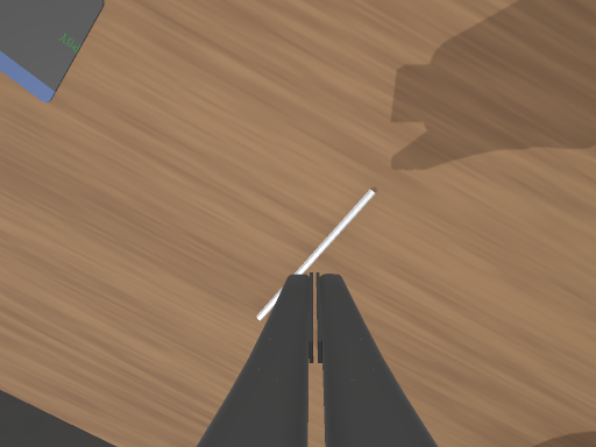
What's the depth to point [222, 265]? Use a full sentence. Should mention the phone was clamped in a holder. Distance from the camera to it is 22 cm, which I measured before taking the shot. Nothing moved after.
The camera is separated from point [222, 265] by 22 cm.
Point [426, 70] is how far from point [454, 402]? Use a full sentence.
Measured point to point, point [454, 402] and point [426, 70] are 19.3 cm apart.
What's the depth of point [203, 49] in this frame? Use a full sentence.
Seen from the camera, point [203, 49] lies at a depth of 19.4 cm.
